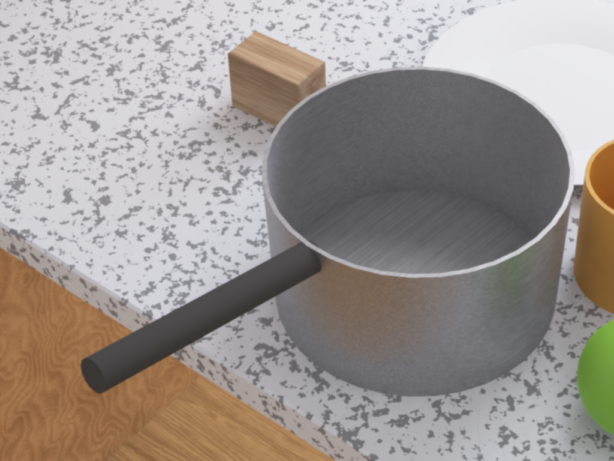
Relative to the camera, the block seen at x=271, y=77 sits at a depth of 117.3 centimeters.
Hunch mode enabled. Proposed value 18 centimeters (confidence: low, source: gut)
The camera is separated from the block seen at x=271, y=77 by 117.3 centimeters.
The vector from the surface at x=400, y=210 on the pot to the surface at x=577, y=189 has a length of 13.3 centimeters.
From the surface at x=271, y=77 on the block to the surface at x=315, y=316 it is 24.6 centimeters.
